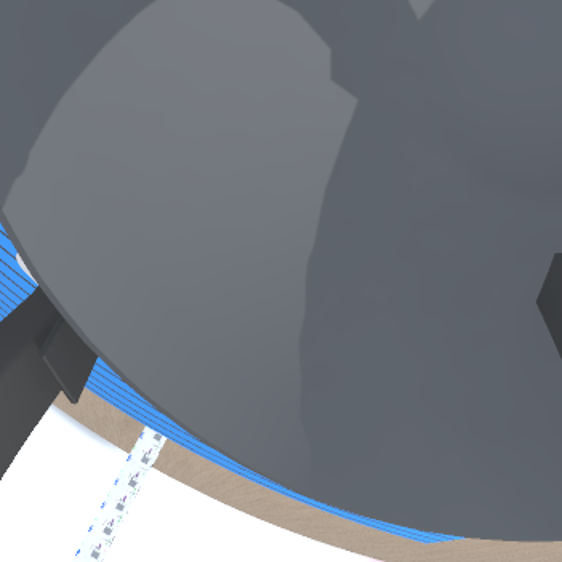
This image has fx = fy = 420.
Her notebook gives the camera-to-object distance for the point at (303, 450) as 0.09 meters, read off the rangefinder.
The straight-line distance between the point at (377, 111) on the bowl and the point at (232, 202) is 0.039 meters.
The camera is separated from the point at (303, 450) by 0.09 meters.
